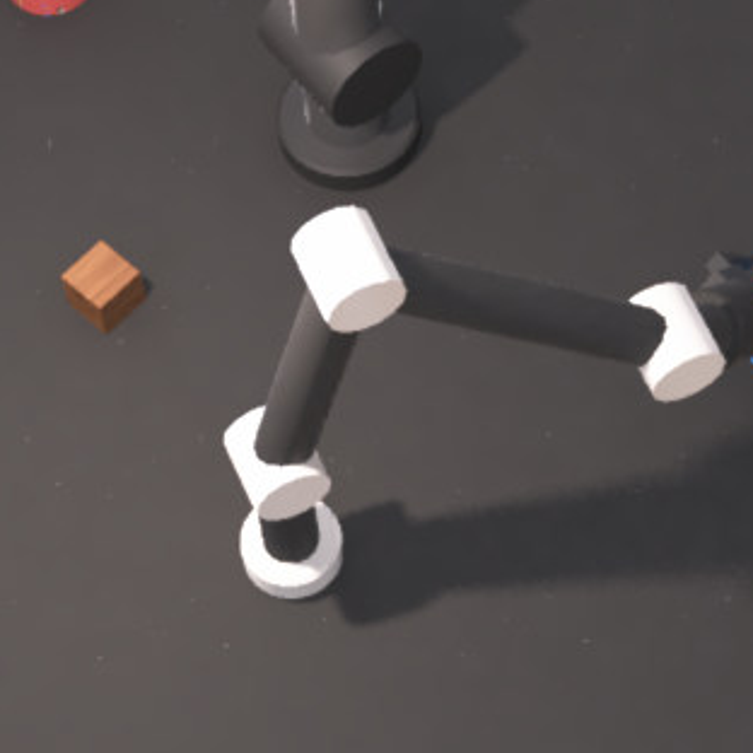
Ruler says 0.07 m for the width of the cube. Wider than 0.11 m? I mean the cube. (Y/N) N
